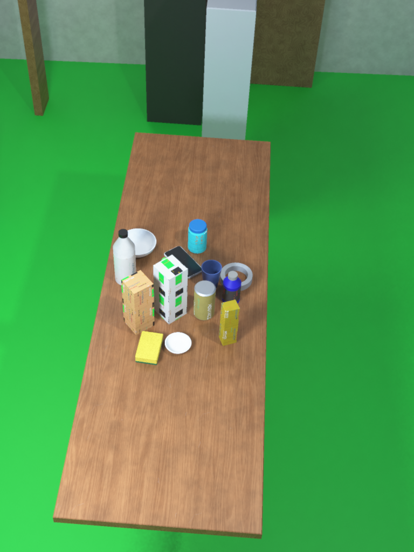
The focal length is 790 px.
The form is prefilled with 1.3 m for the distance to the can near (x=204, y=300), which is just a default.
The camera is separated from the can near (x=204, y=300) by 2.4 m.
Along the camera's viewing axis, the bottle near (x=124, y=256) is 2.5 m out.
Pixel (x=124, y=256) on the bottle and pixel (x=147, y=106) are 2.2 m apart.
